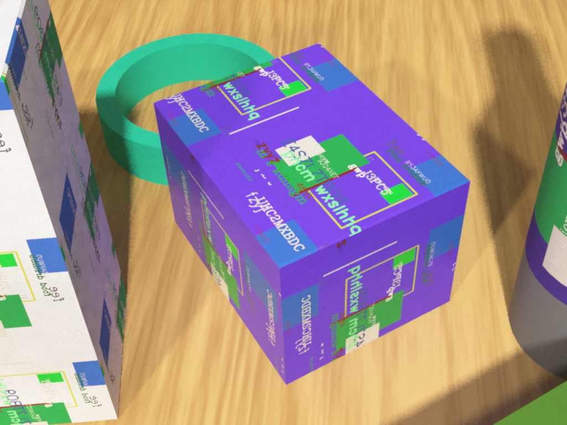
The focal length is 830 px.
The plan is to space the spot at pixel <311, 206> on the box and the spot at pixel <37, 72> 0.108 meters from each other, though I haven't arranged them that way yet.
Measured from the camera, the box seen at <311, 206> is 0.288 meters away.
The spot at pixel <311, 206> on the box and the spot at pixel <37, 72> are 0.103 meters apart.
